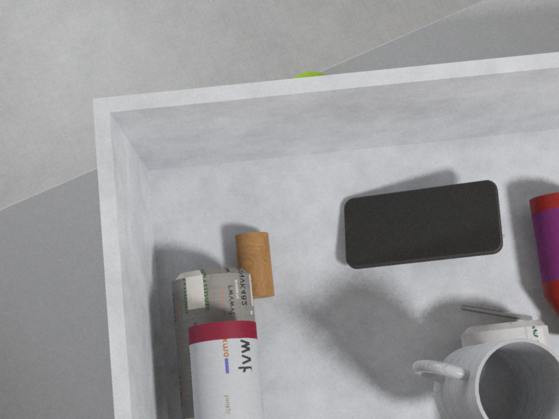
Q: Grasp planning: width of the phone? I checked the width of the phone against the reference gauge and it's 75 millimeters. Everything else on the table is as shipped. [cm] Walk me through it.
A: Actual span ≈ 7.5 cm, as given
So the width is 7.5 cm.
